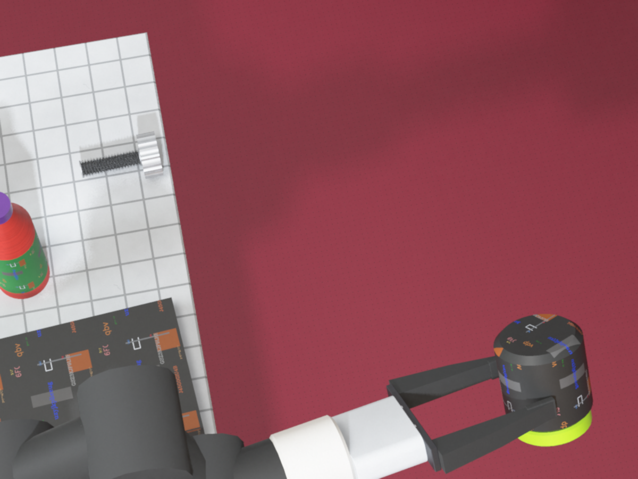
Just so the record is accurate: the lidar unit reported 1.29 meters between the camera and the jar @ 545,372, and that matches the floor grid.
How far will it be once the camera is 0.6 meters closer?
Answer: 0.69 meters
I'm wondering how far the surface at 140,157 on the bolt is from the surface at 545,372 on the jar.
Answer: 0.48 meters
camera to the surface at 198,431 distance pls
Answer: 1.49 meters
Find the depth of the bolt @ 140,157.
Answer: 1.59 meters
